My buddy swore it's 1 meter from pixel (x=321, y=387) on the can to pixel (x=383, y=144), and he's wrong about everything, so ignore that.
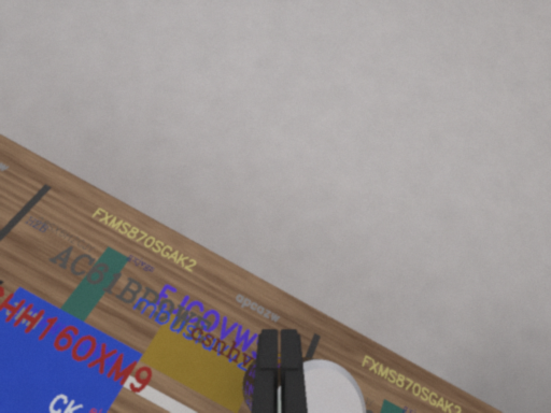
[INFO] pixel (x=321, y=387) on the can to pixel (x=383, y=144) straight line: 1.54 meters.
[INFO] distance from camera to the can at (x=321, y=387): 0.178 meters.
